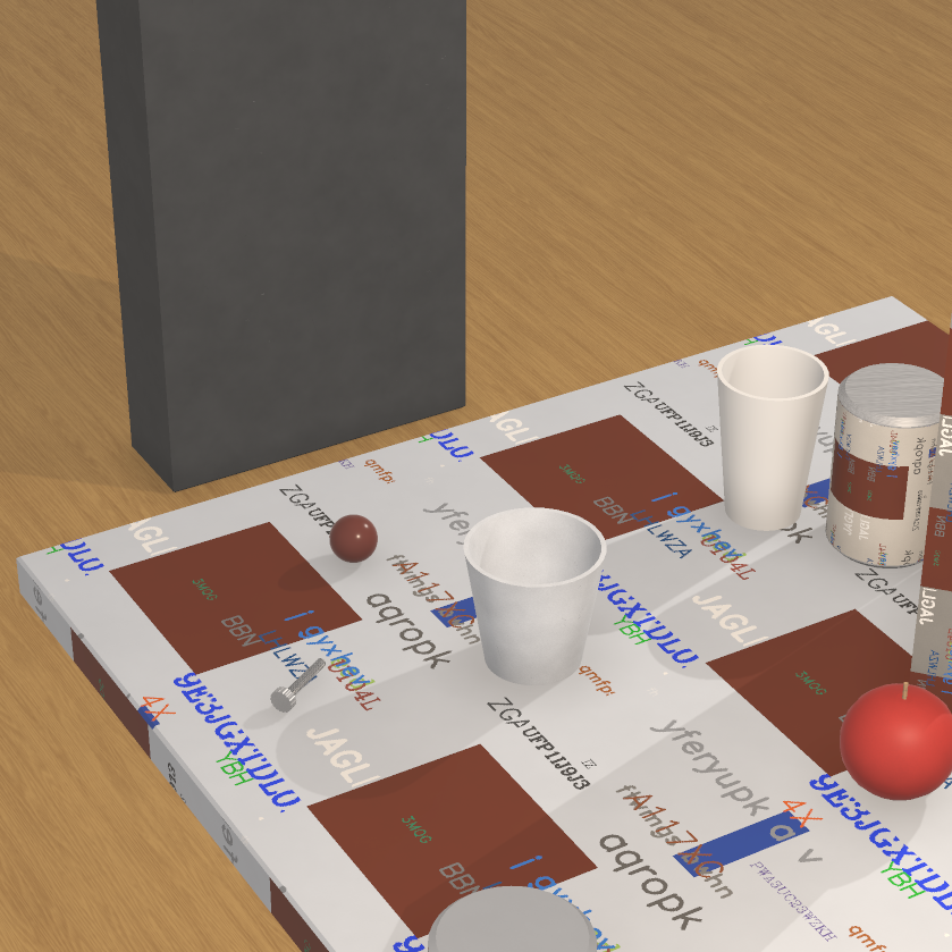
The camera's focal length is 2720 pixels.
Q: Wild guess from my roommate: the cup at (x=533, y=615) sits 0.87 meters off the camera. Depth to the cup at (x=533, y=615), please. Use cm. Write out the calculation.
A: Real size ≈ 10.4 cm
Endpoints: (527, 508), (560, 680)
Size in the image = √((560 − 527)² + (680 − 508)²) = 175 px
Distance from the camera = focal length × real size ÷ size in the image = 2720 × 10.4 ÷ 175 = 161.6 cm
